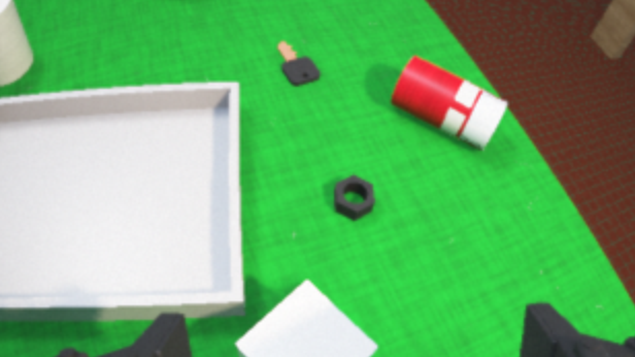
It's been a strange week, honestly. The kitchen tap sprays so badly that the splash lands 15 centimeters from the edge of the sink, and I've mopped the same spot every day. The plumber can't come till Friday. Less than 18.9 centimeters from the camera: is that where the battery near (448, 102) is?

no

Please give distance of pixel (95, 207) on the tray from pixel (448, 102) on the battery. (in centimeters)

It comes to 19.7 centimeters.

